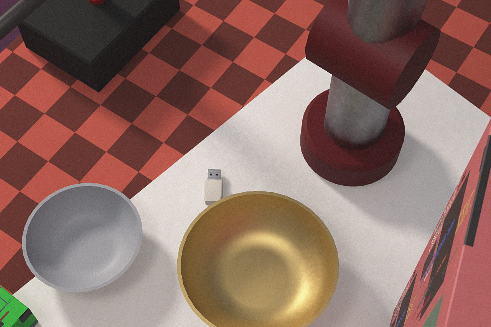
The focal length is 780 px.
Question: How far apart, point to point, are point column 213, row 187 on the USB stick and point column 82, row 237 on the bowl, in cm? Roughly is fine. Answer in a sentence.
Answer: From point column 213, row 187 on the USB stick to point column 82, row 237 on the bowl it is 12 centimeters.

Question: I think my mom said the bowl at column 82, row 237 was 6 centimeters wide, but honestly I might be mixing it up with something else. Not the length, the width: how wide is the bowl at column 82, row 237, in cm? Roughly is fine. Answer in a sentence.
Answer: For the bowl at column 82, row 237, the width is 10 centimeters.

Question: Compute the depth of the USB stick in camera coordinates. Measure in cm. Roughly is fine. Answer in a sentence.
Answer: Measured from the camera, the USB stick is 69 centimeters away.

